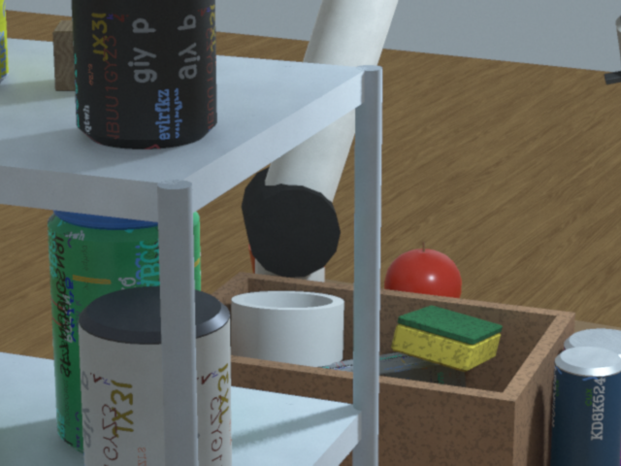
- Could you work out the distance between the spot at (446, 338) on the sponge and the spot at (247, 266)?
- 276.5 centimetres
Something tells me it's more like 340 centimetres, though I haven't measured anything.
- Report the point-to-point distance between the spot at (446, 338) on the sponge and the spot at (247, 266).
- 276.5 centimetres
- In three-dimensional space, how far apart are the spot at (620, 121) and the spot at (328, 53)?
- 403.3 centimetres
